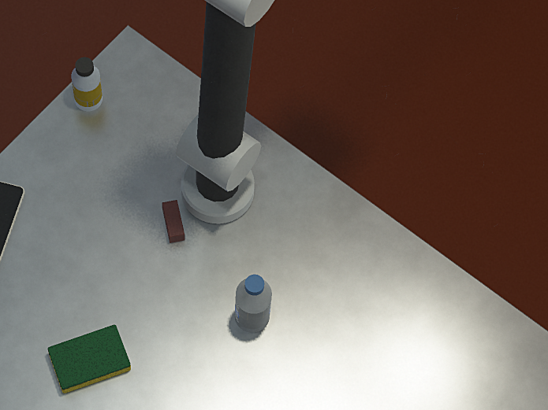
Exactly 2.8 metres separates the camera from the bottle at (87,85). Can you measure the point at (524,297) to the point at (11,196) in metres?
1.2 metres
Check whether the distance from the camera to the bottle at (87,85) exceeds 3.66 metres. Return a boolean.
false
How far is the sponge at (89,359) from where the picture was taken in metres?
2.66 metres
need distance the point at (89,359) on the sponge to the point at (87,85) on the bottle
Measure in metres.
0.46 metres
